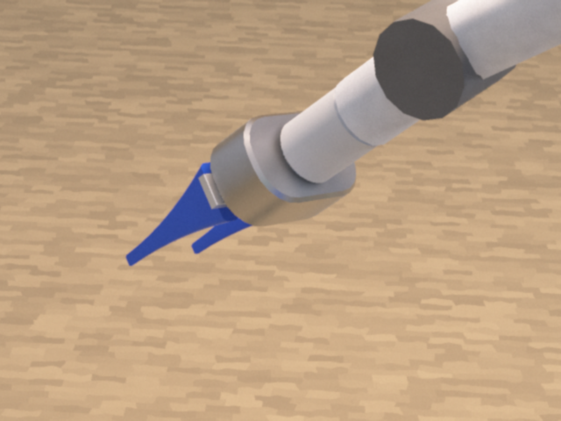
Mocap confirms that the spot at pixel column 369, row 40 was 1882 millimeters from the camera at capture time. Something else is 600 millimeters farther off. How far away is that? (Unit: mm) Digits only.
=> 2482
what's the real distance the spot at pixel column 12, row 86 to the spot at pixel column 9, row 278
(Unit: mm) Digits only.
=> 373
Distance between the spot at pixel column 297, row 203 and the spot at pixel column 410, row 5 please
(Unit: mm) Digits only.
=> 1034
